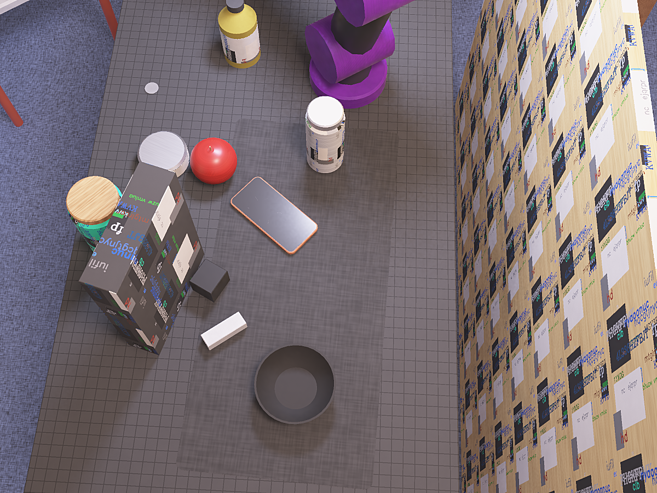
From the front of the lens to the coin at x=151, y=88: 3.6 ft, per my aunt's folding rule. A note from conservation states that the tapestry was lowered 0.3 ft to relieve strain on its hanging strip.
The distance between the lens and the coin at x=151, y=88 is 3.6 ft.
